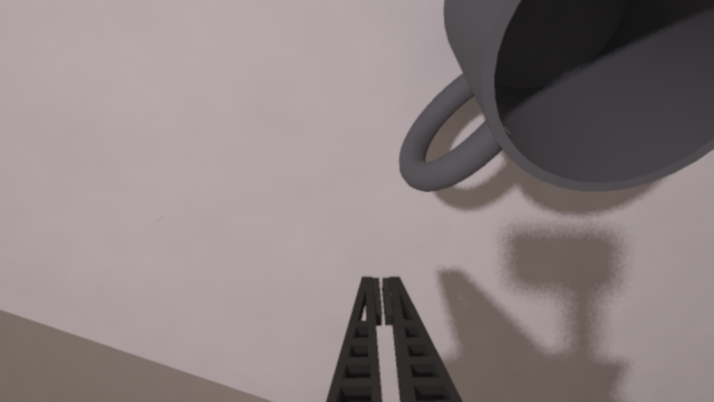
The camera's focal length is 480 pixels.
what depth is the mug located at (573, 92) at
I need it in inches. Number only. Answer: 7.3
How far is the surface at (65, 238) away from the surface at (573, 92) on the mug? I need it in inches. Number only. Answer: 10.2
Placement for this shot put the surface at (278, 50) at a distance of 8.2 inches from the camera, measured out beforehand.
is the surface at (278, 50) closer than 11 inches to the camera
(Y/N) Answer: Y.
